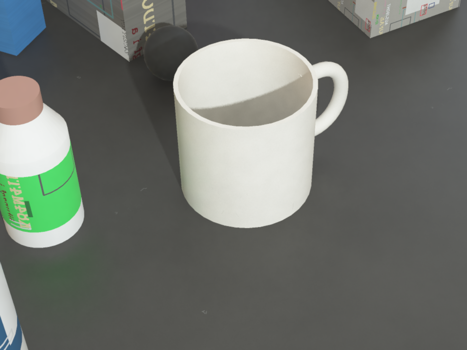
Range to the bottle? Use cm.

52.4 cm.

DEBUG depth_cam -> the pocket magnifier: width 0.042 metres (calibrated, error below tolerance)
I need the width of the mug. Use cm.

9.7 cm.

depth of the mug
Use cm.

53.6 cm.

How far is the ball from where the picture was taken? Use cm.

66.2 cm.

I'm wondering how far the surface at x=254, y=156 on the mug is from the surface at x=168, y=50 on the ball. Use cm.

16.3 cm.

